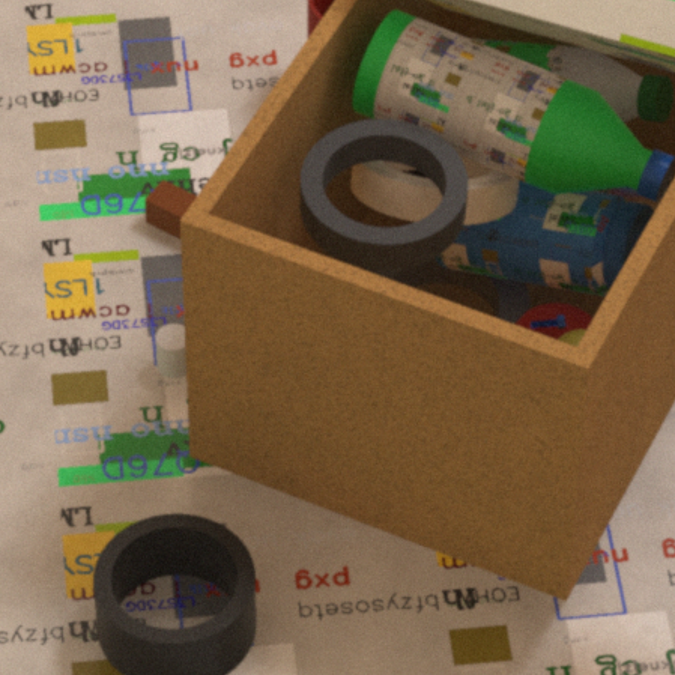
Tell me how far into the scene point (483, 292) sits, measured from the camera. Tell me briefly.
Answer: 2.2 m from the camera.
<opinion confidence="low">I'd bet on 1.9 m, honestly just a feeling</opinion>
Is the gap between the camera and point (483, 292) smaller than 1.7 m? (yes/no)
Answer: no
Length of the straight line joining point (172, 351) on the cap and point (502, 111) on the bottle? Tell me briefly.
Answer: About 0.3 m.
